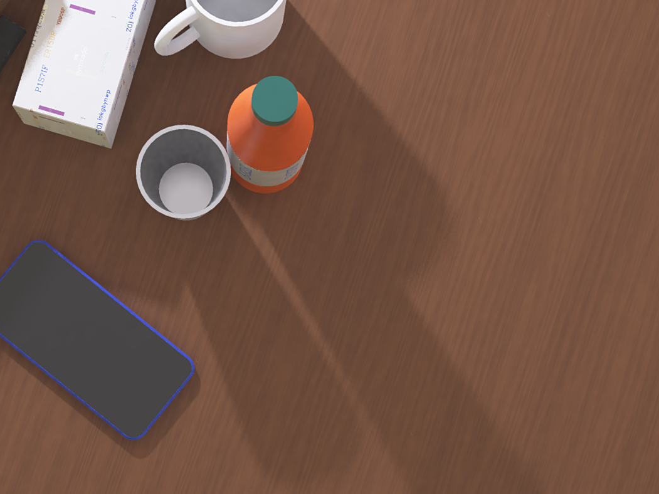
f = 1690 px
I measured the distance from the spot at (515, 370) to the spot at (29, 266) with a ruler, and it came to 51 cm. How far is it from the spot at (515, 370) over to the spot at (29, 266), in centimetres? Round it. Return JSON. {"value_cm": 51}
